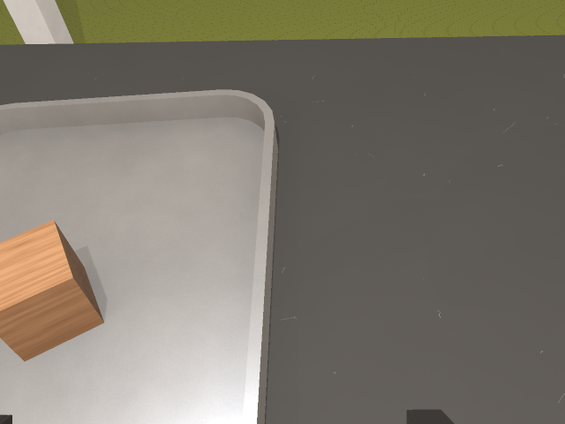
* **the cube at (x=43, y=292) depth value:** 23.4 centimeters.
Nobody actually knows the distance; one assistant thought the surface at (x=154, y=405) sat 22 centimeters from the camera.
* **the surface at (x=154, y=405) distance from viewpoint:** 23.6 centimeters.
